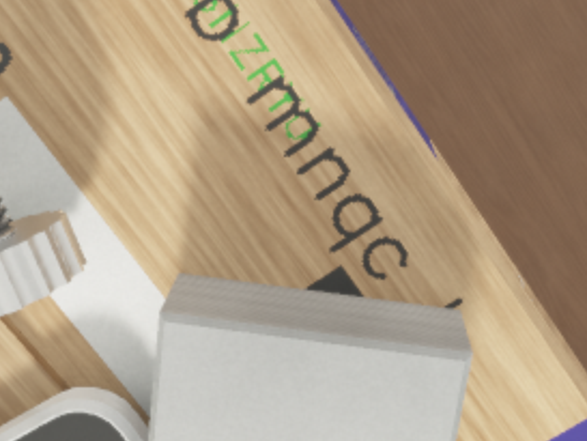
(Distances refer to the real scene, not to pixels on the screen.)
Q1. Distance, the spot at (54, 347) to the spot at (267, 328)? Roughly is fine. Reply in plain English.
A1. Approximately 2 inches.

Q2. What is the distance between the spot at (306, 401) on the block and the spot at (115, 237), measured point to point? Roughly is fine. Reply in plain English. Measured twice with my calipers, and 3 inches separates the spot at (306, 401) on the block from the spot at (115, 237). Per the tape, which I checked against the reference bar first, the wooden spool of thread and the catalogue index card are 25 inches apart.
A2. It's 3 inches, as stated.

